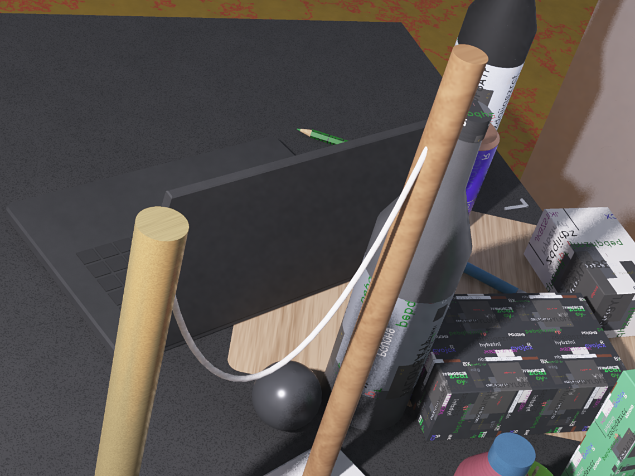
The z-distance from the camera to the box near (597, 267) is 105.3 centimetres.
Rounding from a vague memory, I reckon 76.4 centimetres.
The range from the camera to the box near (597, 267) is 105.3 centimetres.
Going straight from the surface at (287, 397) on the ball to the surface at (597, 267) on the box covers 36.9 centimetres.
